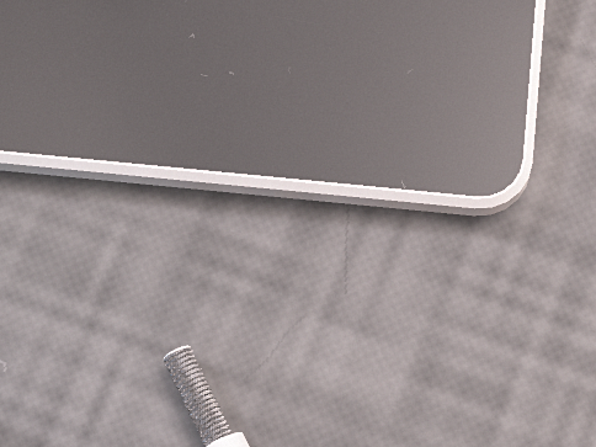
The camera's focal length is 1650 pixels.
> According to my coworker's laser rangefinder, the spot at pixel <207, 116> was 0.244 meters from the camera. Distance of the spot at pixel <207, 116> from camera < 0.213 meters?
no
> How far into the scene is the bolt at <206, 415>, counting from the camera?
approx. 0.232 meters
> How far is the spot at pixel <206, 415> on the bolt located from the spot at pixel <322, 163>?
approx. 0.04 meters
